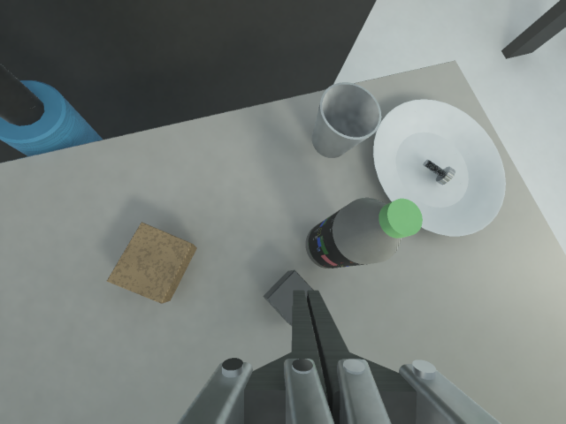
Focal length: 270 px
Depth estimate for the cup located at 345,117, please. 407 mm
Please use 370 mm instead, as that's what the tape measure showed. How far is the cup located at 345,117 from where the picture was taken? 370 mm
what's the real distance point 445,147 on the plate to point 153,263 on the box 436 mm
